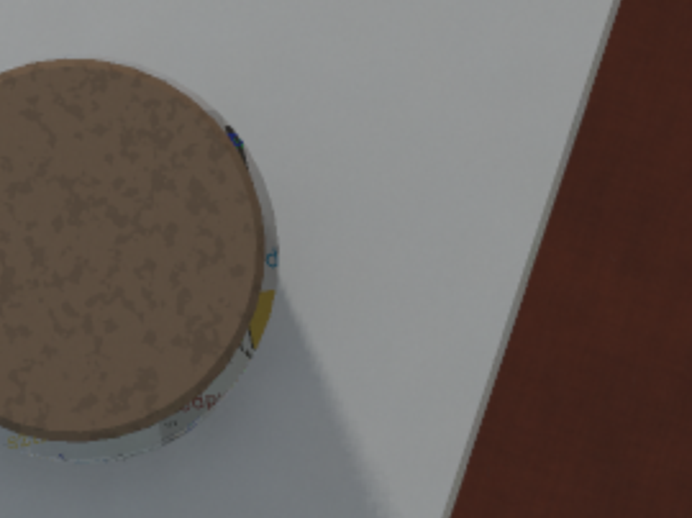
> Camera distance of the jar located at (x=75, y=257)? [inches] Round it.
around 25 inches
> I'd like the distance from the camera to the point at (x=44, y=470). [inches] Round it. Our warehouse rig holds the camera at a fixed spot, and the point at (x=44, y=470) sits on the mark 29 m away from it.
29 m can't be right. It looks like about 29 inches.
